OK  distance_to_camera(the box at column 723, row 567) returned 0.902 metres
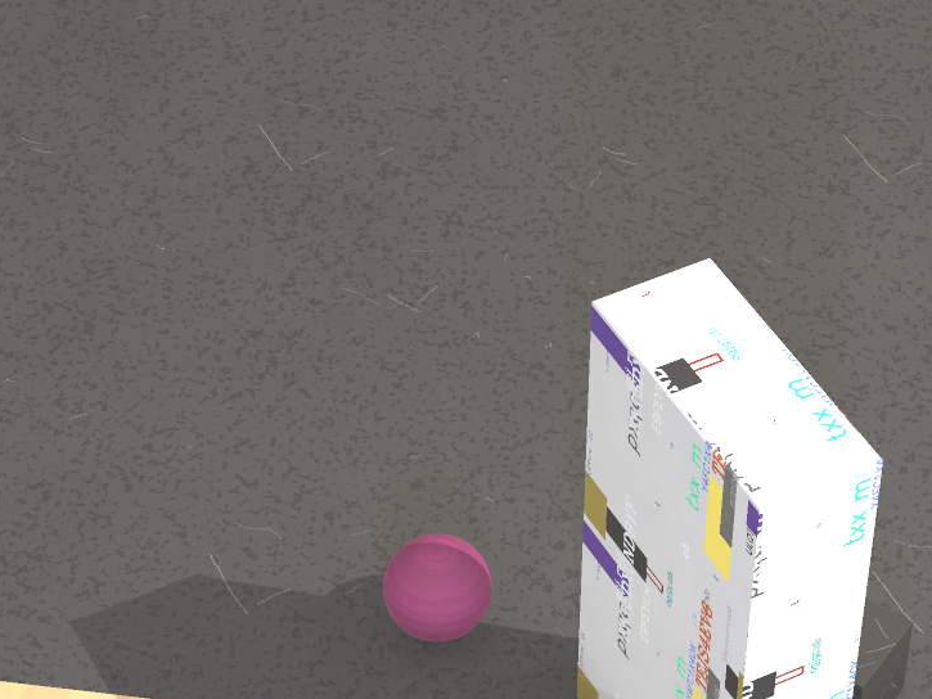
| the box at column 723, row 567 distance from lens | 0.902 metres. |
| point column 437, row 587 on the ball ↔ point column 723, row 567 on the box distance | 0.152 metres. |
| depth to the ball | 1.036 metres. |
